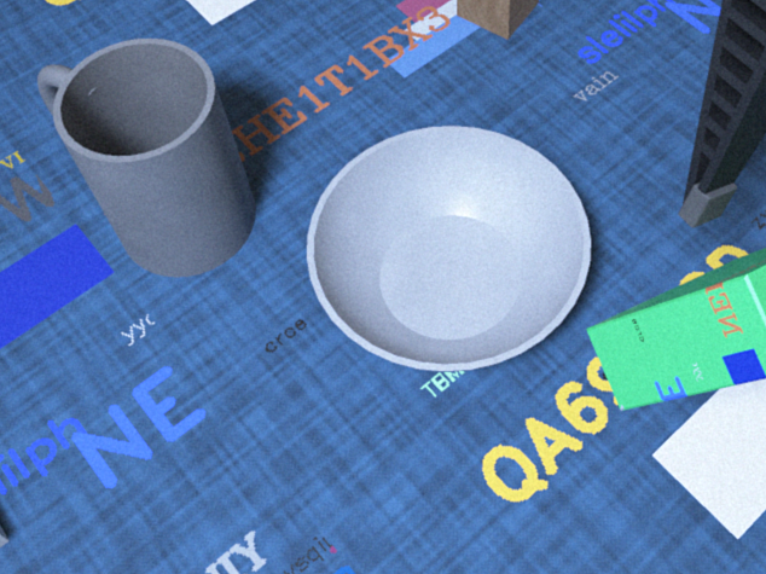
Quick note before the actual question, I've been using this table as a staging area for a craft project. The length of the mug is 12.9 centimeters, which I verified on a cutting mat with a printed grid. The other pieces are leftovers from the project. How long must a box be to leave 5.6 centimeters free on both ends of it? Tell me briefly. That comes to 24.1 centimeters.
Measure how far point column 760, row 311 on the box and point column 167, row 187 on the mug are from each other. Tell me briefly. 29 centimeters
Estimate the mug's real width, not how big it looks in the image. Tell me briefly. 7.1 centimeters
